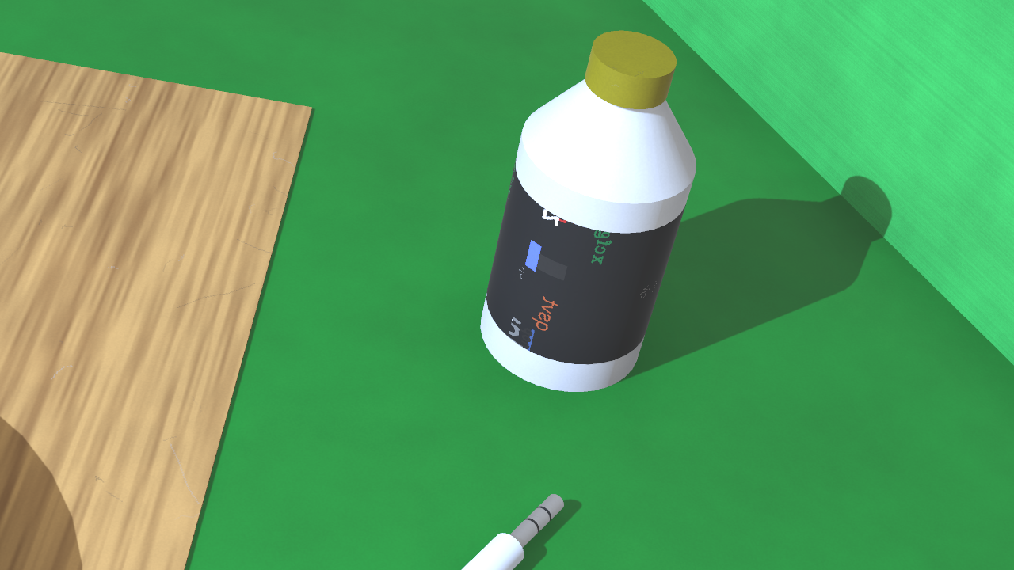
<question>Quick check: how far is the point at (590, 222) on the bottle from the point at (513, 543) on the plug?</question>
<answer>About 11.6 cm</answer>
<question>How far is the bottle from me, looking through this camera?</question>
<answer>About 54.8 cm</answer>
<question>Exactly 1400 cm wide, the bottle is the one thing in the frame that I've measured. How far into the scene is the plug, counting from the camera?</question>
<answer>About 52.2 cm</answer>
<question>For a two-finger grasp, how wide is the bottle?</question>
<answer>About 6.3 cm, going by the photo. Is 1400 cm a typo?</answer>
